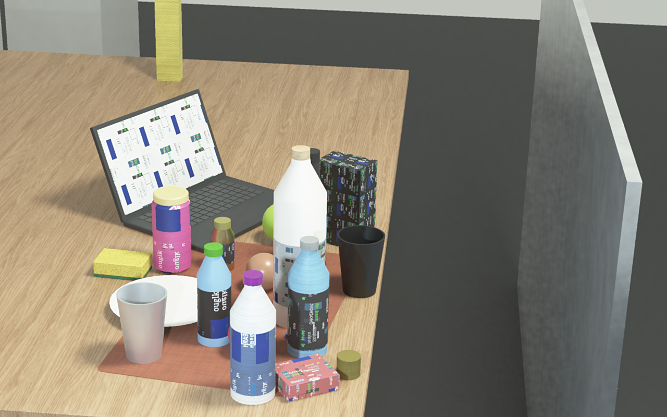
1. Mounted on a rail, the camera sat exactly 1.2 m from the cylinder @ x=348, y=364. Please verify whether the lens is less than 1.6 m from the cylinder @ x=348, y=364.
Yes
